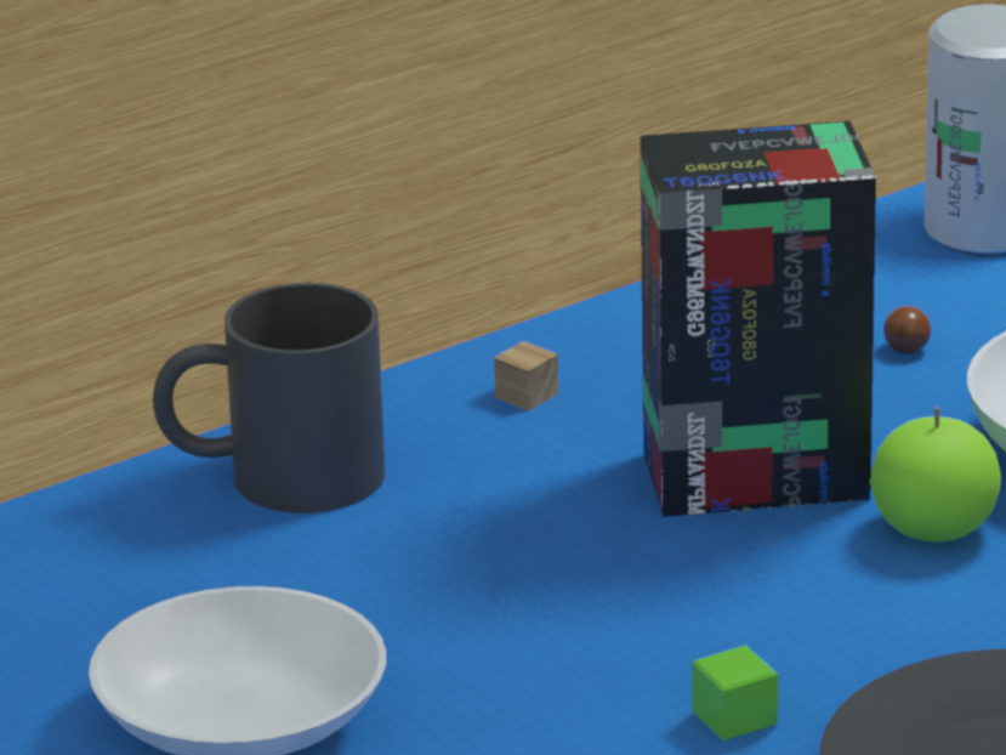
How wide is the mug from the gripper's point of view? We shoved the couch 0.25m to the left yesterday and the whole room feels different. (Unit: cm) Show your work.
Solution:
Depth ≈ 216.2 cm
Edges: (153, 404), (381, 394)
Size in pixels = √((381 − 153)² + (404 − 394)²) = 228 px
Focal length ≈ 4490 px
Physical size = depth × size in pixels ÷ focal length = 216.2 × 228 ÷ 4490 = 11.0 cm
